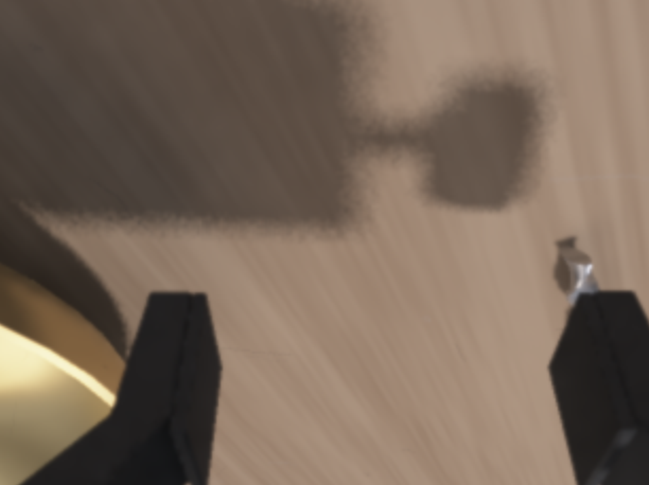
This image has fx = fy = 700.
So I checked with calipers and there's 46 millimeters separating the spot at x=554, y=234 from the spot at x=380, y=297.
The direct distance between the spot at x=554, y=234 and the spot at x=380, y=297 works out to 46 millimeters.
